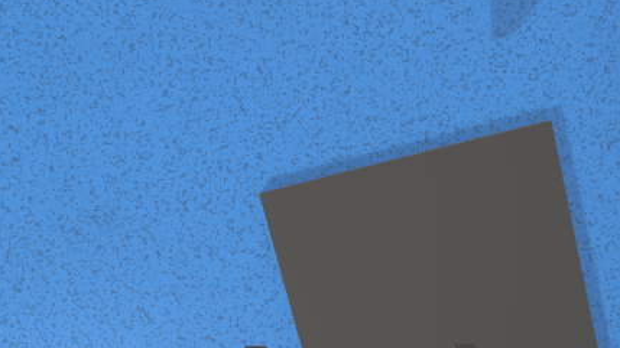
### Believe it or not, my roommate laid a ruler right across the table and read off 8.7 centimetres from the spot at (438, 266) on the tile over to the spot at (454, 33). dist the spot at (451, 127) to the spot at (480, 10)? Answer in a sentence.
As the crow flies, the spot at (451, 127) to the spot at (480, 10) is 4.4 centimetres.

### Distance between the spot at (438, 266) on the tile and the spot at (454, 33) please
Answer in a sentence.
In the real scene, the spot at (438, 266) on the tile and the spot at (454, 33) are separated by 8.7 centimetres, point to point.

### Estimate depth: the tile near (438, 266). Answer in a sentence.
Measured from the camera, the tile near (438, 266) is 21.9 centimetres away.

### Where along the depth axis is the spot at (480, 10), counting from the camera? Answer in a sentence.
The distance between the lens and the spot at (480, 10) is 21 centimetres.

